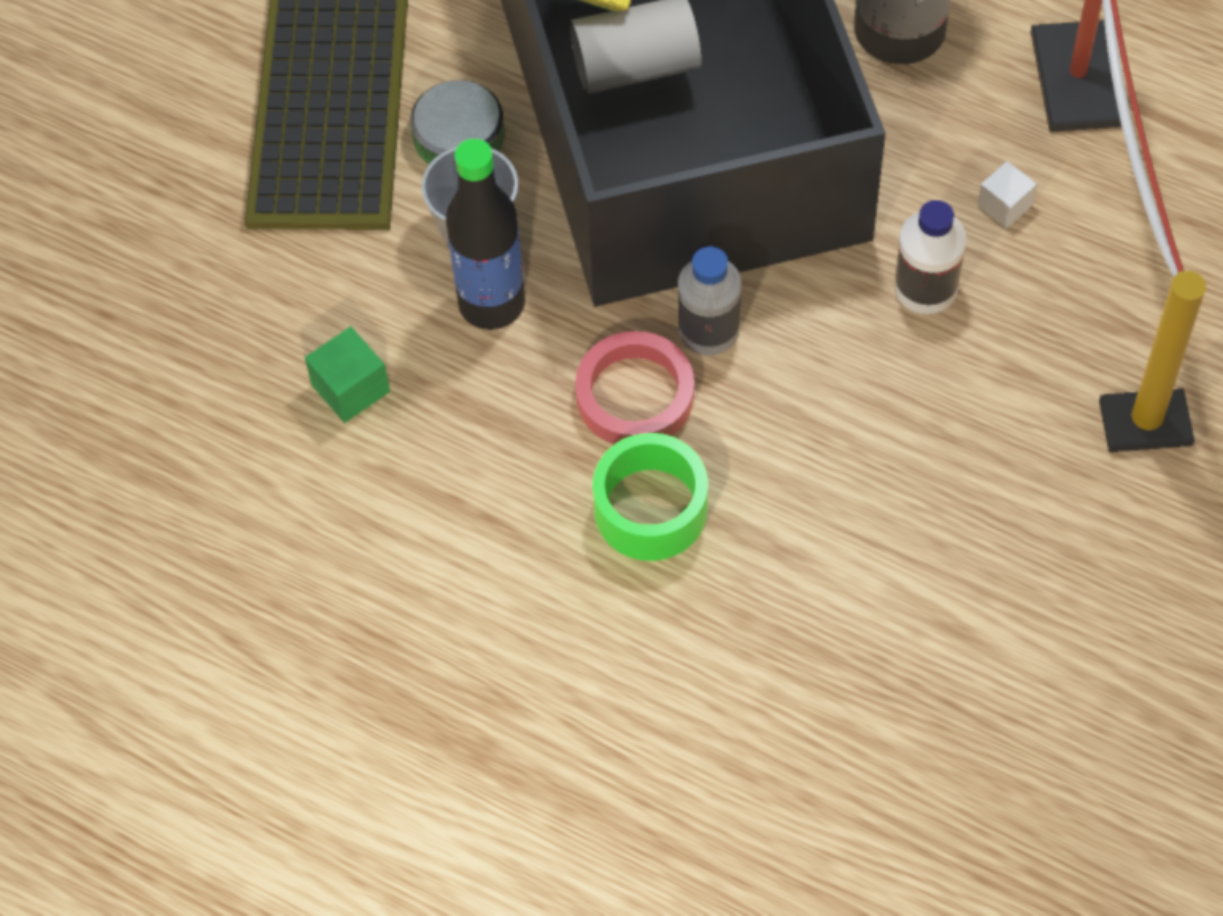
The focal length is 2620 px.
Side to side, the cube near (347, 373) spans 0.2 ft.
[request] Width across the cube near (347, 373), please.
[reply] 0.2 ft
